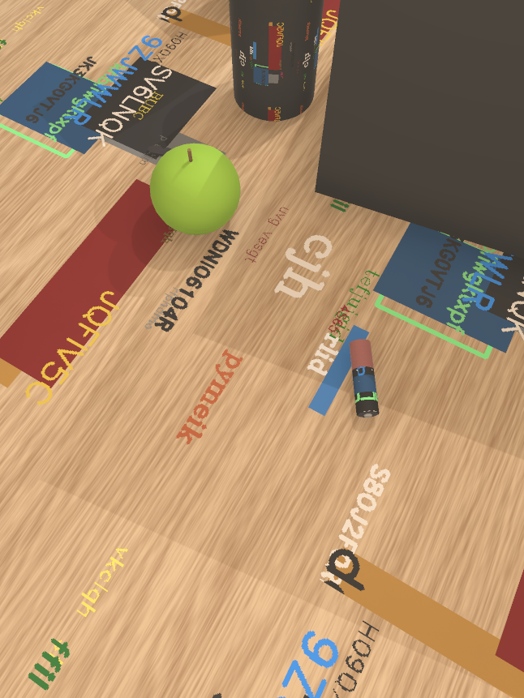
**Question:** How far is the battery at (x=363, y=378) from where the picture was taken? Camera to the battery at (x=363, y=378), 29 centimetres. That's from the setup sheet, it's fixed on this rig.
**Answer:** 29 centimetres

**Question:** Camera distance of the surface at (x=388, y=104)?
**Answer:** approx. 27.4 centimetres

